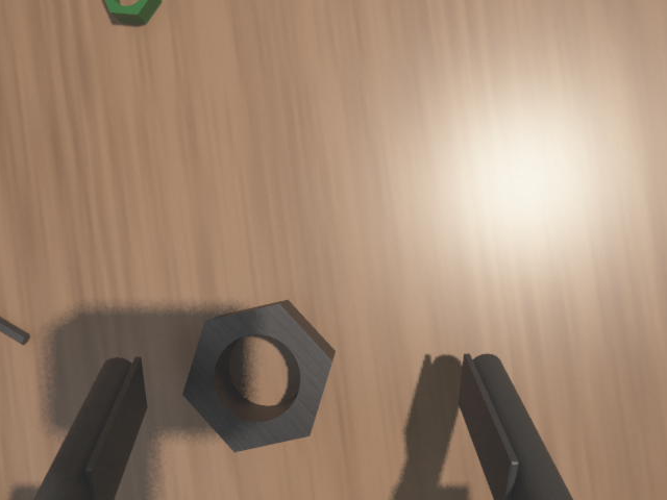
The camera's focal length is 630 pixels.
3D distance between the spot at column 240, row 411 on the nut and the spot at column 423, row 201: 0.071 meters.
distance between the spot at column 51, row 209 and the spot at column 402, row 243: 0.095 meters.
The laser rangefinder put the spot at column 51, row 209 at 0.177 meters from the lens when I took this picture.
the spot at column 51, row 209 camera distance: 0.177 meters.
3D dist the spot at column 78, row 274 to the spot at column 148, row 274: 0.02 meters.
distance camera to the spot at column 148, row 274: 0.175 meters.
